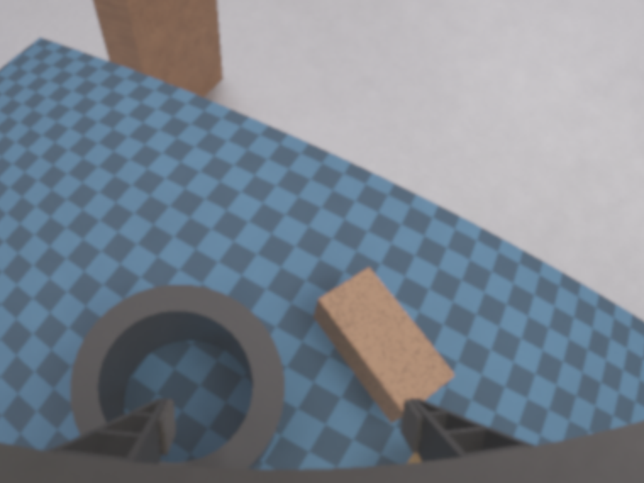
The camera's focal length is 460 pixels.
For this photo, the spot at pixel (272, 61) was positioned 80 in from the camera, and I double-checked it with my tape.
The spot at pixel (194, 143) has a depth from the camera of 18.4 in.
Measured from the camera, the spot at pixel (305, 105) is 74.6 in away.
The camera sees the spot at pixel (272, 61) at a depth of 80 in.
